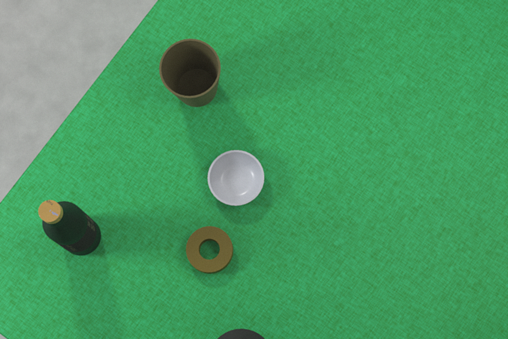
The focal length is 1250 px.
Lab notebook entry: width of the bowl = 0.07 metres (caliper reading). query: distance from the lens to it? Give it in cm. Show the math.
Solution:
Physical size = 7.0 cm (from the question)
Endpoints: (207, 177), (263, 177)
Size in the image = 263 − 207 = 56 px
Distance from the camera = focal length × physical size ÷ size in the image = 1250 × 7.0 ÷ 56 = 156.2 cm
